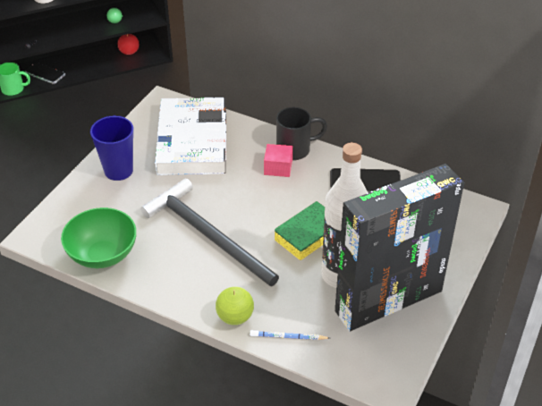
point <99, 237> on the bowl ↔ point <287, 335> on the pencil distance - 0.42 m
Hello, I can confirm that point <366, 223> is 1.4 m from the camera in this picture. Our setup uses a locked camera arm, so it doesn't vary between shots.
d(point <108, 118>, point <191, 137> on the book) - 0.18 m
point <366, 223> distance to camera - 1.4 m
